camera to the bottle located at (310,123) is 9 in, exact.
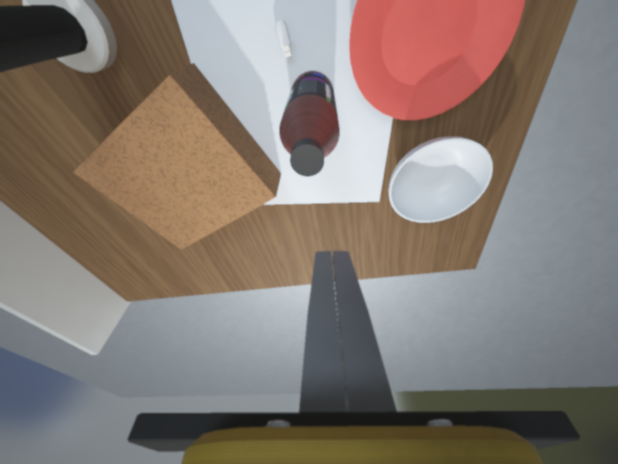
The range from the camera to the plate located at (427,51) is 13 in.
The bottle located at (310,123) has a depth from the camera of 9 in.
